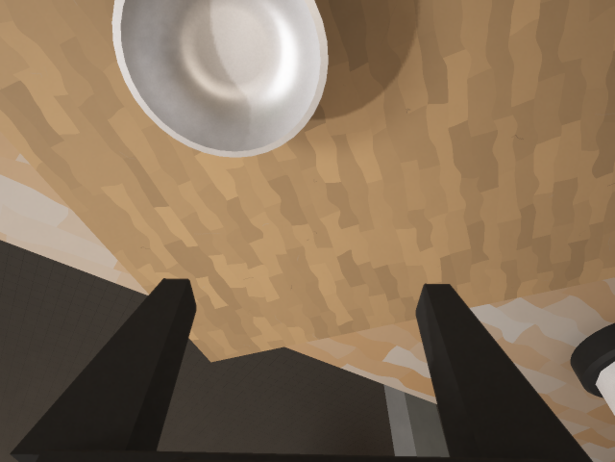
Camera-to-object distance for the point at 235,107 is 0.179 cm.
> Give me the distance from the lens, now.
That 0.179 cm doesn't fit this picture. I'd estimate 0.179 meters.
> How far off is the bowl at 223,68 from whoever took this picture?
Roughly 0.17 meters.
